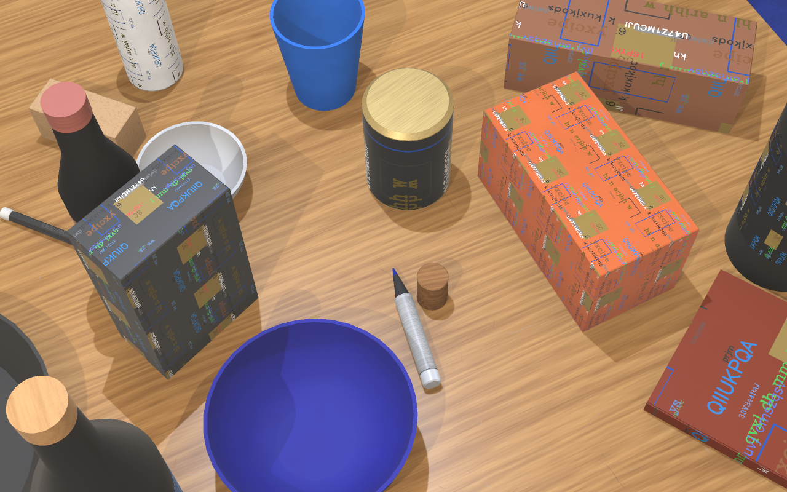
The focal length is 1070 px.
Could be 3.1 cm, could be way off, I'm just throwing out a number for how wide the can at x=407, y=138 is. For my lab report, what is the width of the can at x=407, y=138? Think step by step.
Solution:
Depth ≈ 86.5 cm
Opposite edges: (364, 139), (451, 139)
Apparent size = 451 - 364 = 87 px
Real size = depth * apparent size / focal length = 86.5 * 87 / 1070 = 7.0 cm
